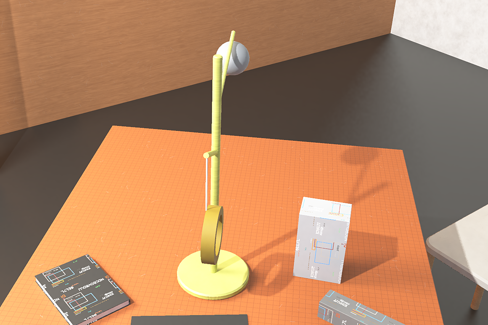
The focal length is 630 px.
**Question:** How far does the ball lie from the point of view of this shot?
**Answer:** 121 cm

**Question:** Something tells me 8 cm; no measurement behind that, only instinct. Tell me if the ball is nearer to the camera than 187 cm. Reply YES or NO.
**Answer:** YES

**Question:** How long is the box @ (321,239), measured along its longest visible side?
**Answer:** 17 cm

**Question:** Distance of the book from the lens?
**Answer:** 124 cm

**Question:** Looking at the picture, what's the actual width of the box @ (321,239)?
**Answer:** 10 cm

